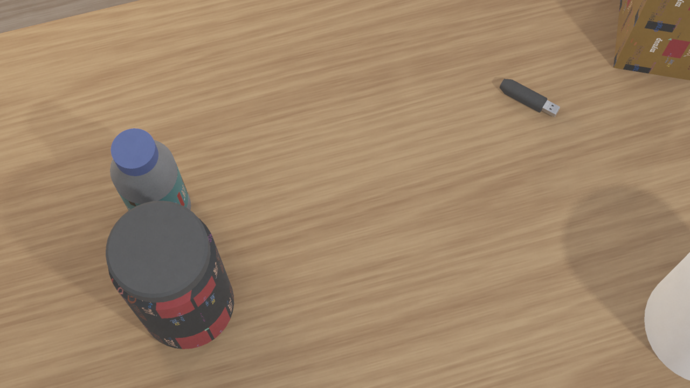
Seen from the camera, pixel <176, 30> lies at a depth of 84 cm.
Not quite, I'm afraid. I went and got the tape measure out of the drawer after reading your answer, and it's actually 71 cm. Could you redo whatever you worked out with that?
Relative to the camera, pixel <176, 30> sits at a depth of 71 cm.
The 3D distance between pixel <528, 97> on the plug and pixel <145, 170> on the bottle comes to 26 cm.
